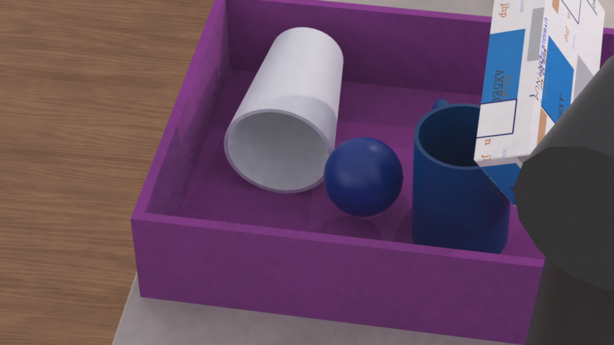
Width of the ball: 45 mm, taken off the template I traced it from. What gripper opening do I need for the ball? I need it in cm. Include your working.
Physical size = 4.5 cm (your figure)
There's nothing to calculate: the width is 4.5 cm.
